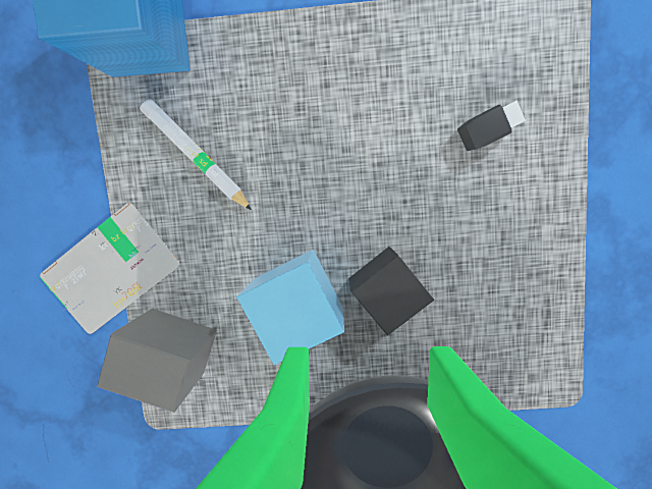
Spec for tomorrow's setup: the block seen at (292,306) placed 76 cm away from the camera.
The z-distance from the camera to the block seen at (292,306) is 19.6 cm.
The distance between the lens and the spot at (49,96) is 22.9 cm.
